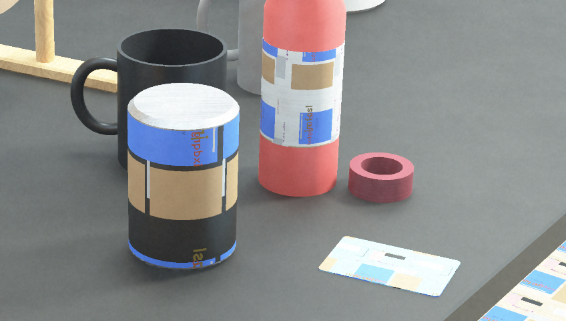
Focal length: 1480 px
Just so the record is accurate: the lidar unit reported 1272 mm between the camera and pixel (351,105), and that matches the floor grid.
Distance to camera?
1272 mm
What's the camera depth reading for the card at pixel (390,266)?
1013 mm
